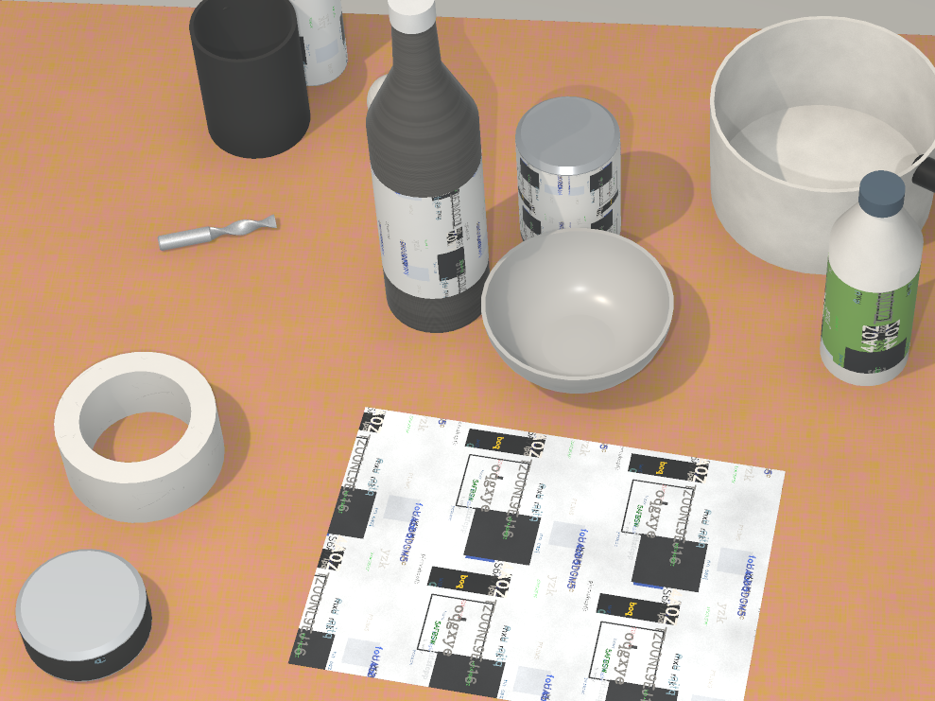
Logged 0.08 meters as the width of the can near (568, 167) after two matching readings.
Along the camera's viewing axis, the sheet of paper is 2 meters out.
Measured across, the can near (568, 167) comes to 0.08 meters.
